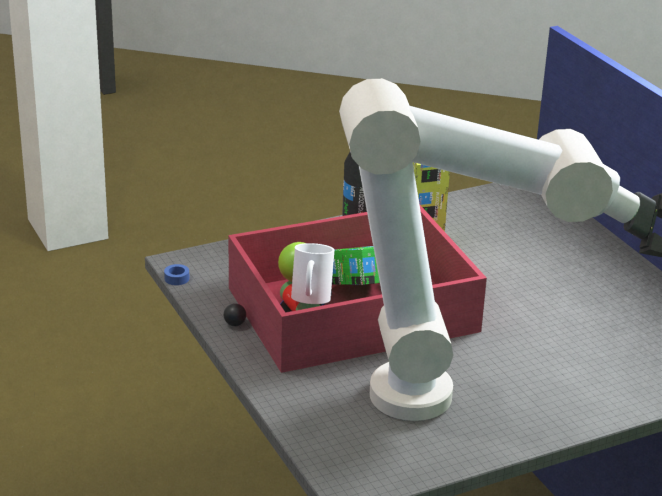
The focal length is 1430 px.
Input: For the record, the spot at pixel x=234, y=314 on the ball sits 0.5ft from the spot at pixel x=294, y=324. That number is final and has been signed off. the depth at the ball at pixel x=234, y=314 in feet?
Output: 7.3ft.
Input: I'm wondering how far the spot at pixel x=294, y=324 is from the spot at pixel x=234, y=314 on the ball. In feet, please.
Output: 0.5ft.
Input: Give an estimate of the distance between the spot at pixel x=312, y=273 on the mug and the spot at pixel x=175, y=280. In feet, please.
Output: 0.9ft.
